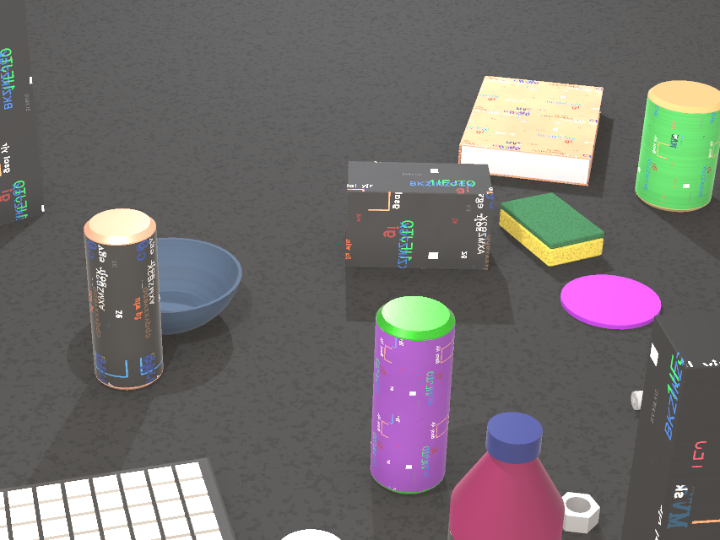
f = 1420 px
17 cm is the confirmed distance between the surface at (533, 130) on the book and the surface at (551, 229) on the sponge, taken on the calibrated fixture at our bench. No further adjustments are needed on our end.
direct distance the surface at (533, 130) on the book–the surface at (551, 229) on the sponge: 17 cm
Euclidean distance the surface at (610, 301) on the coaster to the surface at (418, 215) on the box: 15 cm
